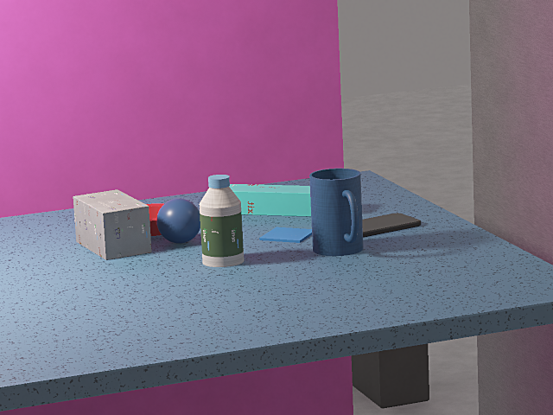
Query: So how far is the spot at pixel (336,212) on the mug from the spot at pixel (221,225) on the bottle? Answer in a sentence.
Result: A string stretched from the spot at pixel (336,212) on the mug to the spot at pixel (221,225) on the bottle would measure 0.5 ft.
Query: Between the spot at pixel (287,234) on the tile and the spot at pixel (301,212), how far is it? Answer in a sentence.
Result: The Euclidean distance from the spot at pixel (287,234) on the tile to the spot at pixel (301,212) measures 0.4 ft.
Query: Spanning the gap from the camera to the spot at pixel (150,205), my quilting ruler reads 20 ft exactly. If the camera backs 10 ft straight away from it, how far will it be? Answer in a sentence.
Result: It works out to 30 ft.
